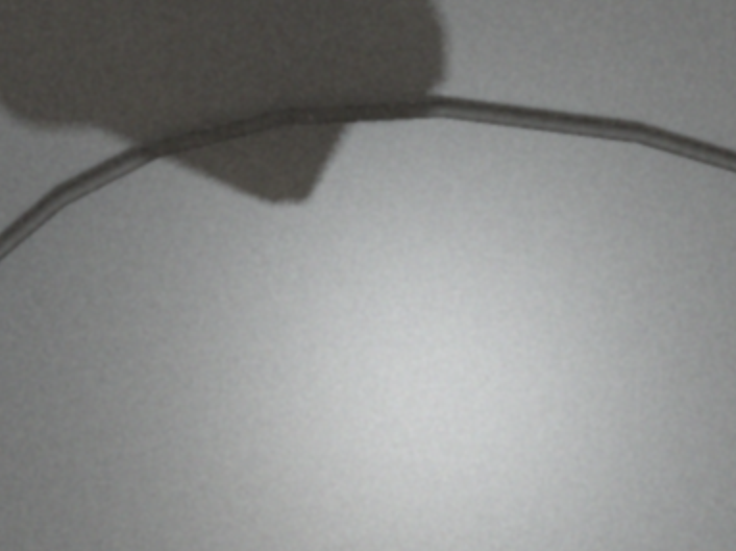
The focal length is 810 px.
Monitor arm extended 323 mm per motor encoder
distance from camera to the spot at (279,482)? 243 mm
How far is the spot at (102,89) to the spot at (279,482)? 123 mm
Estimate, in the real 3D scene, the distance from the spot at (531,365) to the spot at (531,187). 52 mm
